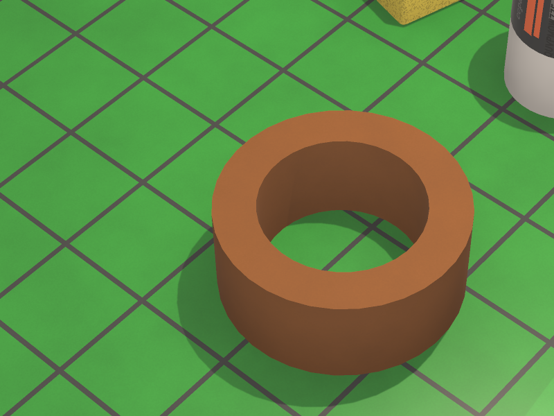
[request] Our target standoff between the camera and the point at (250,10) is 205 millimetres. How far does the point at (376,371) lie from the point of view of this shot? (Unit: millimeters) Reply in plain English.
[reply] Roughly 682 millimetres from the viewpoint.
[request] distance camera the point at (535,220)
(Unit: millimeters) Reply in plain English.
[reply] It's 736 millimetres away.
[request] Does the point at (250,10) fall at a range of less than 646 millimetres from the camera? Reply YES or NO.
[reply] NO
